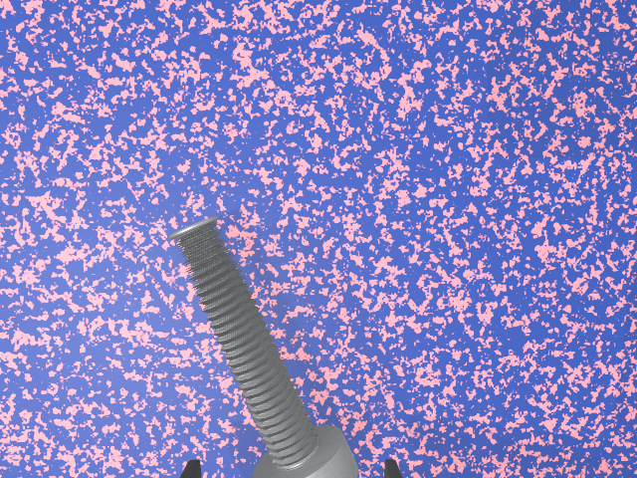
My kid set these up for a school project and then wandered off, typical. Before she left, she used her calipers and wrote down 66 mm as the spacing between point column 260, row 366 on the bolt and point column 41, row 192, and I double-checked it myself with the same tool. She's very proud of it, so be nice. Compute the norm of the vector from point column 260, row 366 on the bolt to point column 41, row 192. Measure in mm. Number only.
66
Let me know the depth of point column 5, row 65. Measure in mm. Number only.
119
